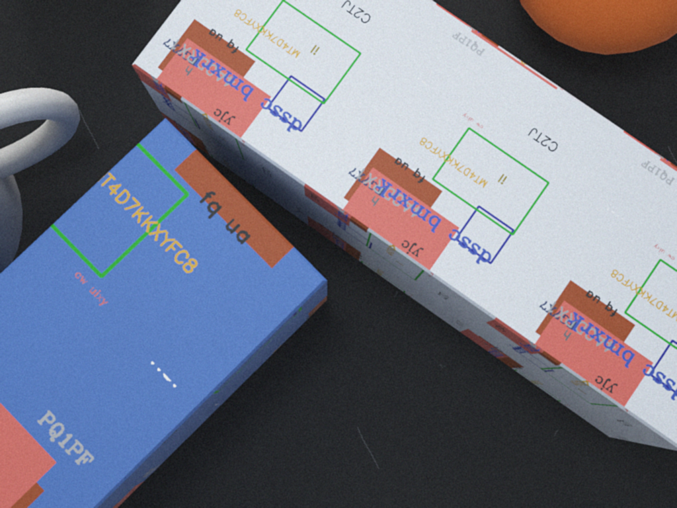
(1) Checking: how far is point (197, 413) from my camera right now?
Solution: 29.6 cm
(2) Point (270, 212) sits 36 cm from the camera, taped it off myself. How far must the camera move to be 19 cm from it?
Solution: 17 cm
